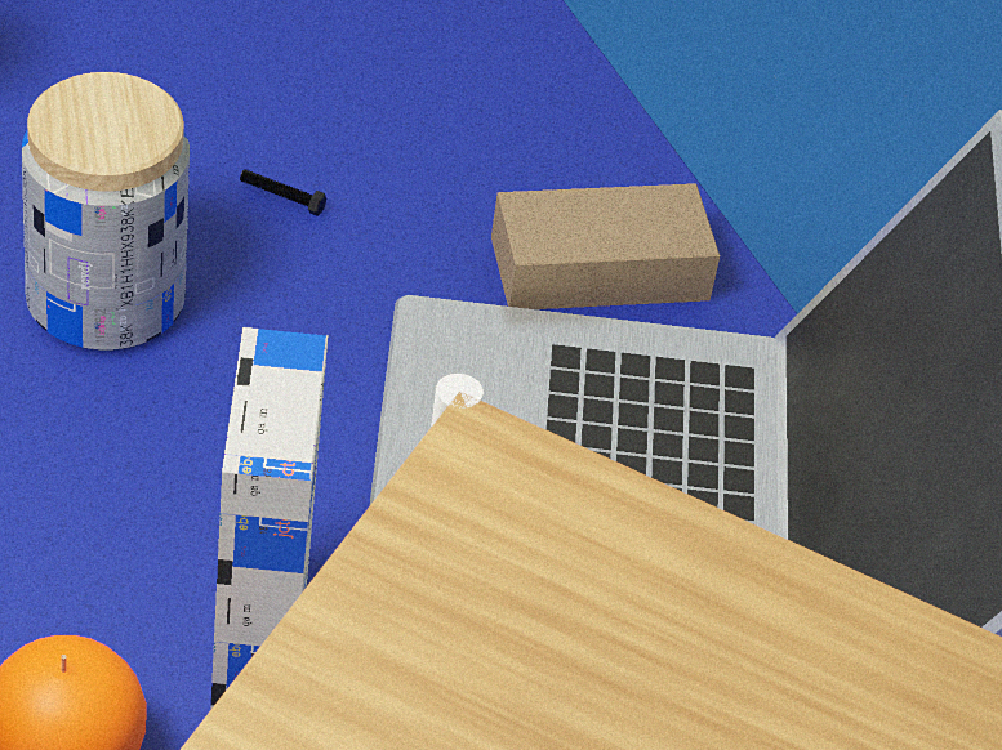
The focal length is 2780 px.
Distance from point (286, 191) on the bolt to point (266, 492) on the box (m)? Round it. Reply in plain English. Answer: About 0.4 metres apart.
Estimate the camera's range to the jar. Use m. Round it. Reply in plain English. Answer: Maybe 1.4 metres.
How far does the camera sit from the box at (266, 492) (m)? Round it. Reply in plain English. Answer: It's roughly 1.2 metres from the lens.
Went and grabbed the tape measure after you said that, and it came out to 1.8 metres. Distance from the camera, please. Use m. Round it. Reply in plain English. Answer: I'll go with the given 1.8 metres.
